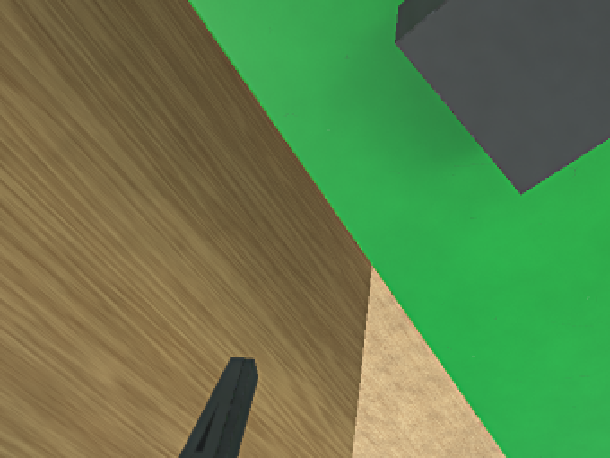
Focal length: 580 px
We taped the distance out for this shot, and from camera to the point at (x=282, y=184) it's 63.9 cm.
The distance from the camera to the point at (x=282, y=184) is 63.9 cm.
